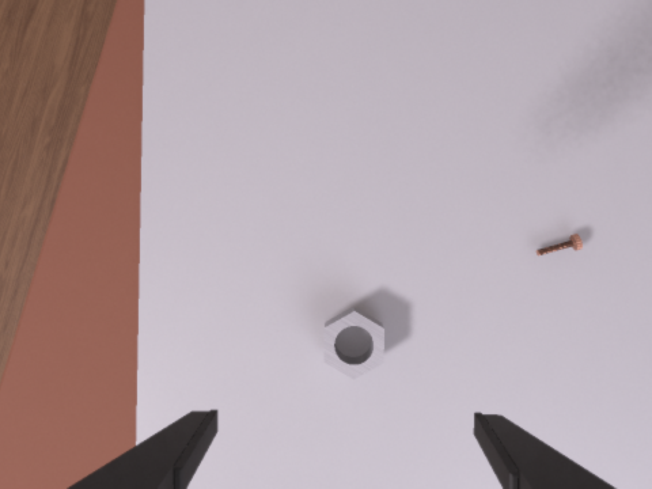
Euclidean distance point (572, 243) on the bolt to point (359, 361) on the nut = 106 mm.
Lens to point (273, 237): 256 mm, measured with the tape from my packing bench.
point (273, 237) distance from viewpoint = 256 mm.
